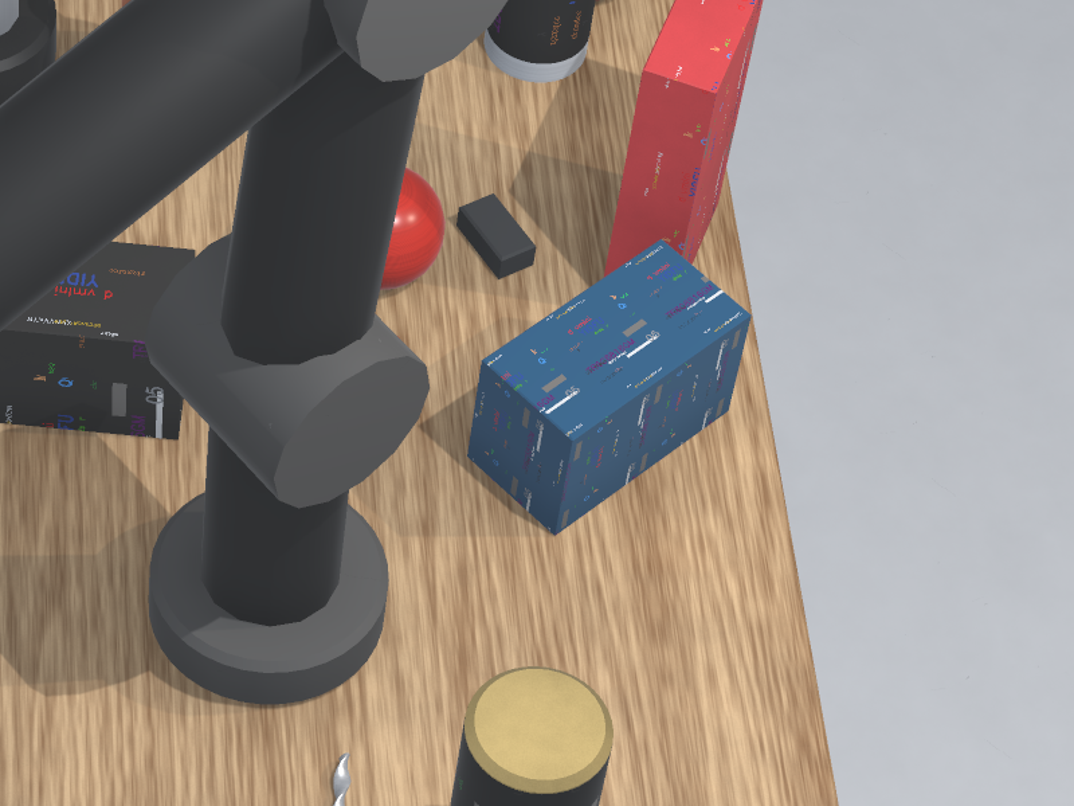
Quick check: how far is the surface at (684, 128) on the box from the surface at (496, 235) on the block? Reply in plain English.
Straight line: 0.15 m.

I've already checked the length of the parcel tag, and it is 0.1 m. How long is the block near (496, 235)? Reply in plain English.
It measures roughly 0.05 m.

